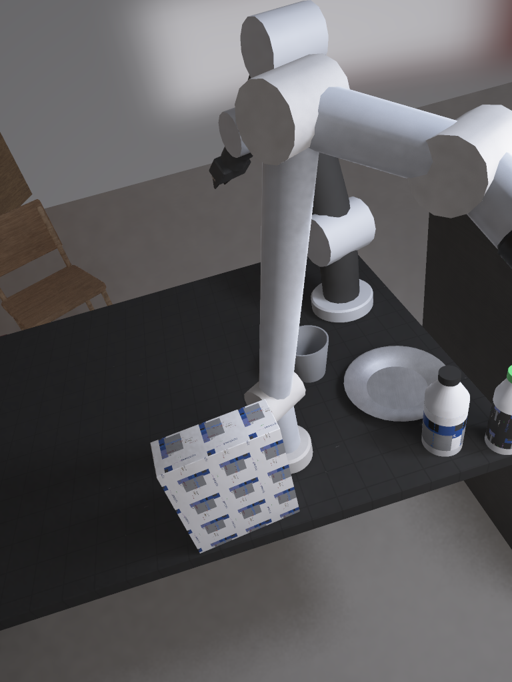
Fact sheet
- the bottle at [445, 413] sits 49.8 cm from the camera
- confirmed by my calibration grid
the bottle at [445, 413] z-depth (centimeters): 49.8
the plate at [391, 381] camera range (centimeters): 64.9
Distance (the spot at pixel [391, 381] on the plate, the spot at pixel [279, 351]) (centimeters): 28.4
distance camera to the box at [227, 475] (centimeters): 44.6
